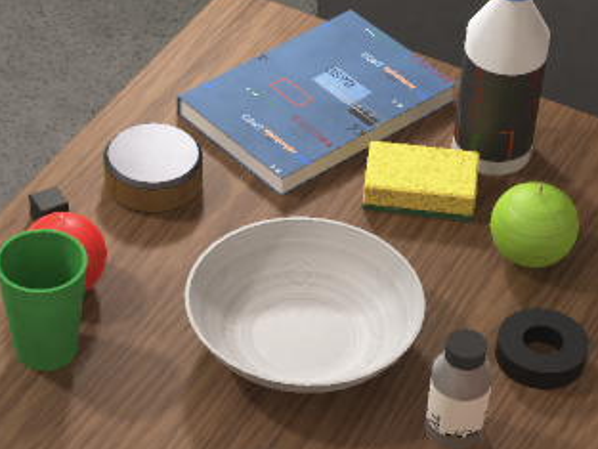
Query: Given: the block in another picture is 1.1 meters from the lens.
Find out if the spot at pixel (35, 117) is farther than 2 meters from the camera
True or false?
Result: true
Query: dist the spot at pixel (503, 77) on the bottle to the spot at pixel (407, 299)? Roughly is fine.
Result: 0.2 meters
